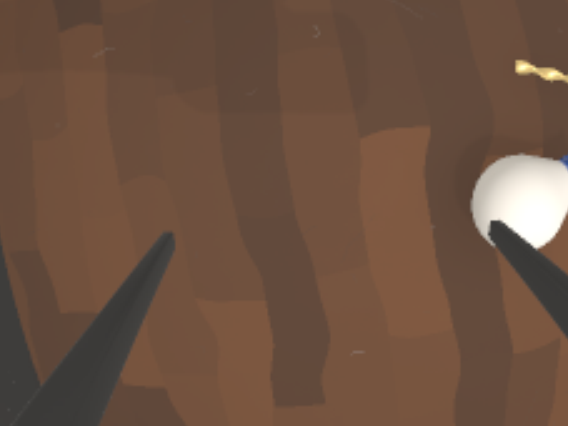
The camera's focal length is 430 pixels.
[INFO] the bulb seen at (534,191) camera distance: 0.21 m
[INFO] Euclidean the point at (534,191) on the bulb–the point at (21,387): 0.53 m
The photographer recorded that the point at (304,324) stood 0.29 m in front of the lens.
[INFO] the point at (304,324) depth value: 0.29 m
